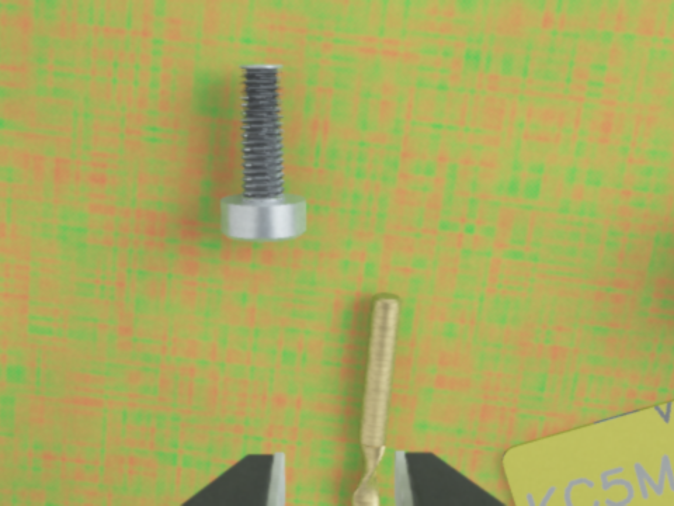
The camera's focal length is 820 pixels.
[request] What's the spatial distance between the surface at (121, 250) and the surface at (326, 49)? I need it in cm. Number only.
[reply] 5
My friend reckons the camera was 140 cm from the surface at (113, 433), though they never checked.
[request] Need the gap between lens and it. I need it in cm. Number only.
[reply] 17
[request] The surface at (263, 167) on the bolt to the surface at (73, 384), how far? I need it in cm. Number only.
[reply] 6
